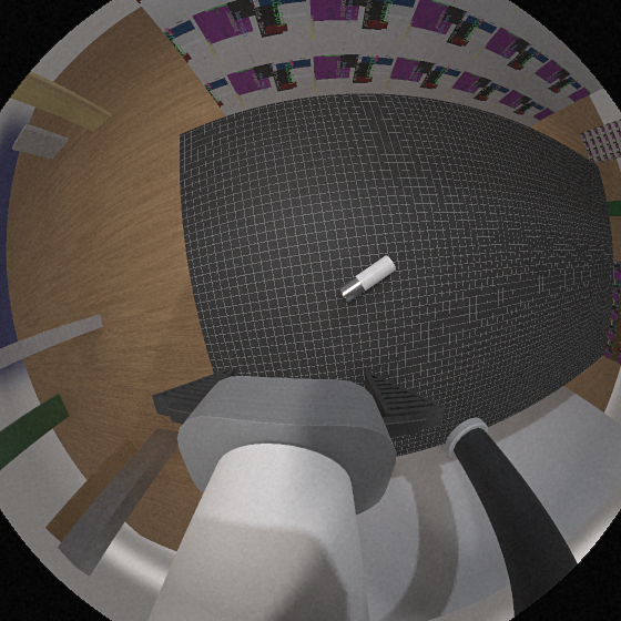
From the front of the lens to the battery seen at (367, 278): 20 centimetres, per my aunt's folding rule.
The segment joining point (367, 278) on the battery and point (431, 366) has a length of 13 centimetres.
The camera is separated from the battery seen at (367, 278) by 20 centimetres.
